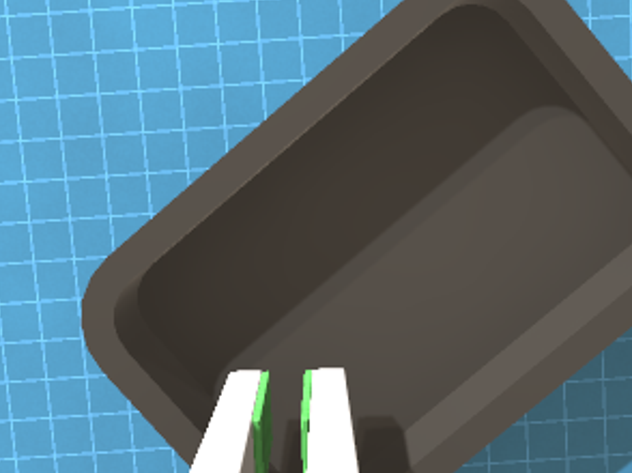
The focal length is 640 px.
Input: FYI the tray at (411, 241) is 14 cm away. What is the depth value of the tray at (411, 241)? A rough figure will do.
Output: 14 cm.
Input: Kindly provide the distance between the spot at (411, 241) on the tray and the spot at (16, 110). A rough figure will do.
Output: 9 cm.
